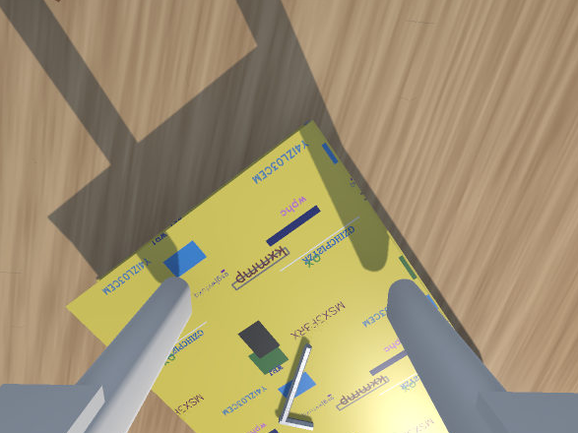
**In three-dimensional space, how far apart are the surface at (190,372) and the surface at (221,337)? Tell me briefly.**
Around 24 millimetres.

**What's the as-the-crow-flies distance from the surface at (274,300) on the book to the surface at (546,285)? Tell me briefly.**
Somewhere around 148 millimetres.

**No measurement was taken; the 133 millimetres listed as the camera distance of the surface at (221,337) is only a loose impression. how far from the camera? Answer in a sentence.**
It's about 144 millimetres away.

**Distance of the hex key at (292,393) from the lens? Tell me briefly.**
Approximately 150 millimetres.

